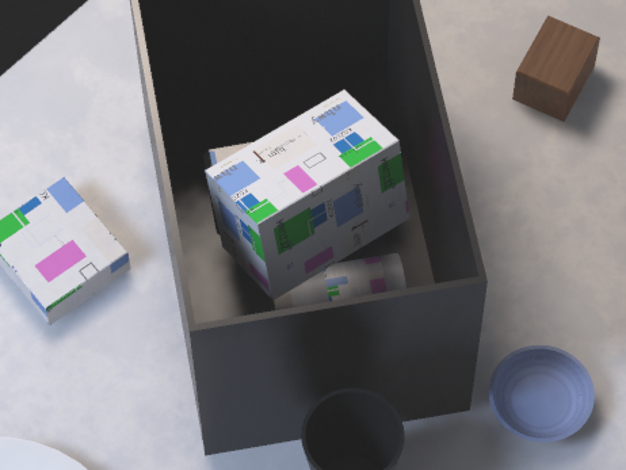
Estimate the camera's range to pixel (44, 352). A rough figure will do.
Around 1.8 metres
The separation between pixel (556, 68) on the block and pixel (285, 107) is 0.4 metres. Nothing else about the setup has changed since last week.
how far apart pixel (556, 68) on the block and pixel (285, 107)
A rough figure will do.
0.4 metres
